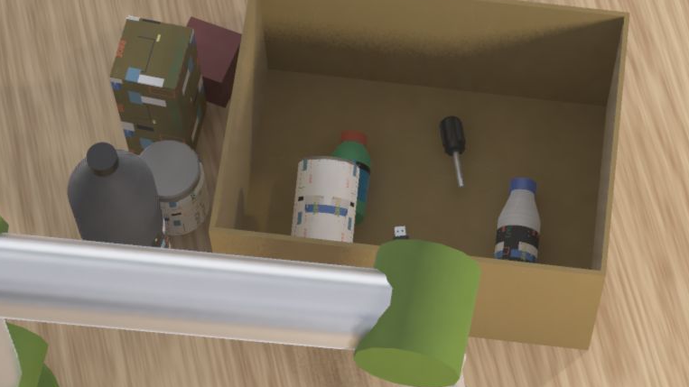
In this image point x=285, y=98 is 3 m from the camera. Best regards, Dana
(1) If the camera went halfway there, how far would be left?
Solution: 1.5 m
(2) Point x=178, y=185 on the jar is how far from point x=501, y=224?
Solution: Approximately 0.4 m
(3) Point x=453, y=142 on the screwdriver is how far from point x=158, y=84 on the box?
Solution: Approximately 0.4 m
